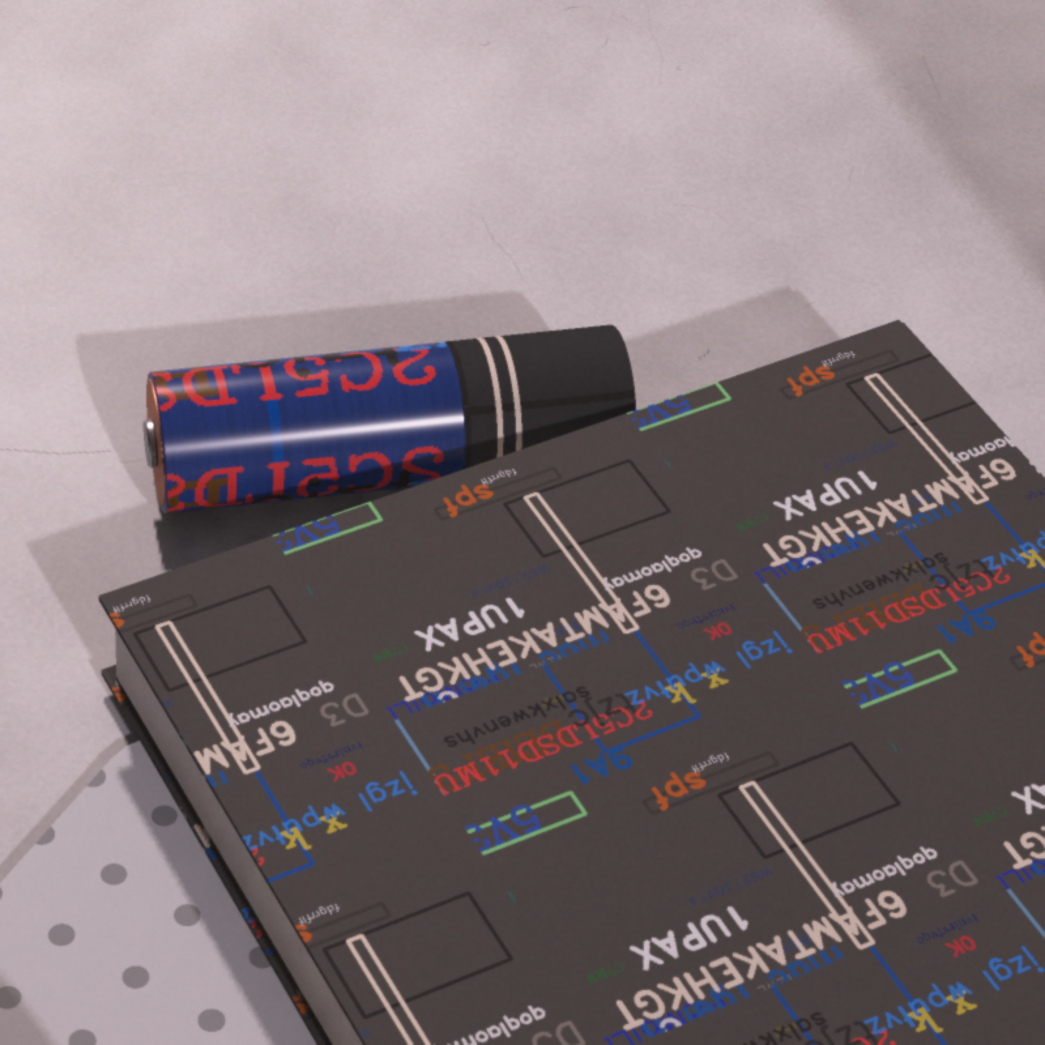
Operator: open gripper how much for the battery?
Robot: 2 cm, roughly.
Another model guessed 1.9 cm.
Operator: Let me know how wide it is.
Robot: Approximately 2 cm.
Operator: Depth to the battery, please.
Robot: Close to 44.3 cm.
